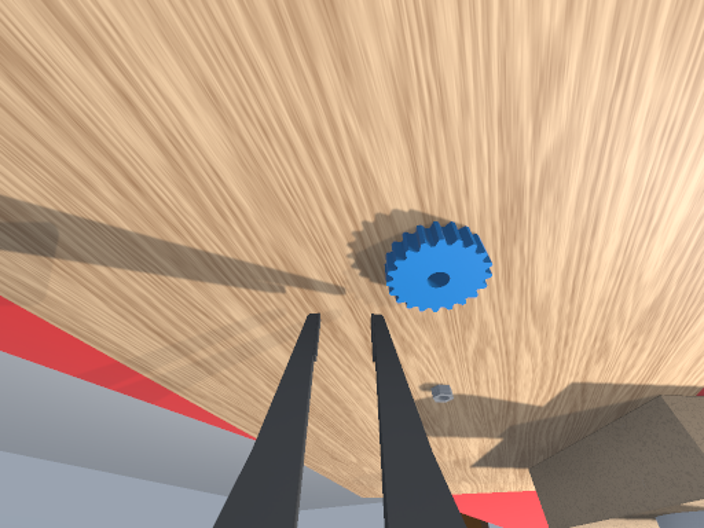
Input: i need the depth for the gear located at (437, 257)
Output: around 4.3 inches
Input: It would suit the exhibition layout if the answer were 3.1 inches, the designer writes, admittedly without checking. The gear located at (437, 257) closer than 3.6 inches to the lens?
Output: no
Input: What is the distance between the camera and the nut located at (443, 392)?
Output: around 7.8 inches
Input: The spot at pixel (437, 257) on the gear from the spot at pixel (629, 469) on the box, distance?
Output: around 10.7 inches
